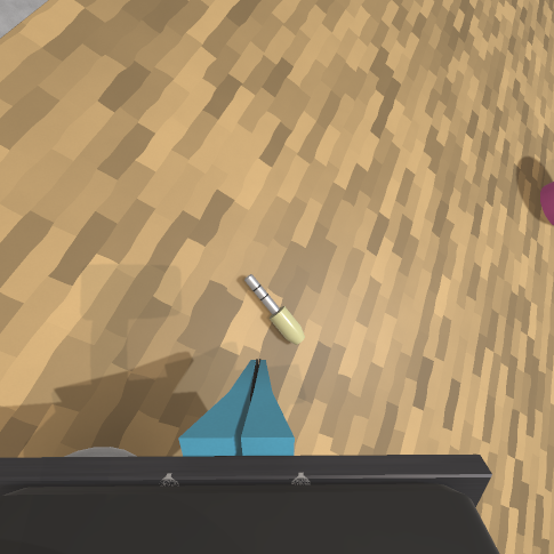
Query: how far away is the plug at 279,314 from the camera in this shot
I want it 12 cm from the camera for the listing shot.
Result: 17.3 cm.
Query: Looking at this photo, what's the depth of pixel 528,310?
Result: 28.3 cm.
